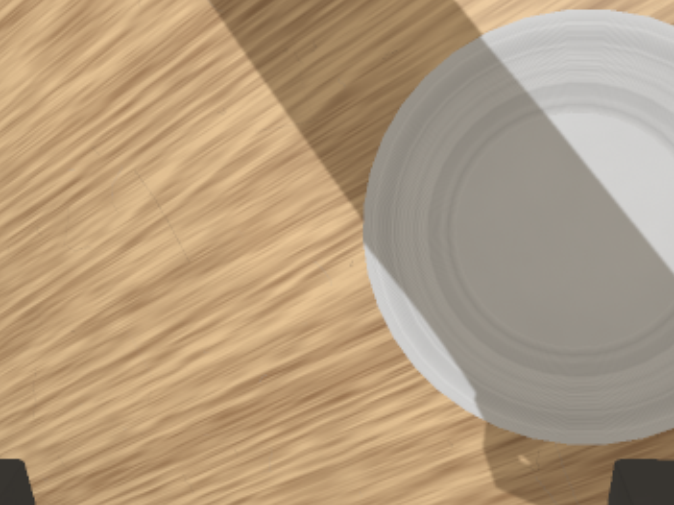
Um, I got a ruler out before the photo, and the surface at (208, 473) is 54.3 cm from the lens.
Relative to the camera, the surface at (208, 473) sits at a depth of 54.3 cm.
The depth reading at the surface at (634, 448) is 41.9 cm.
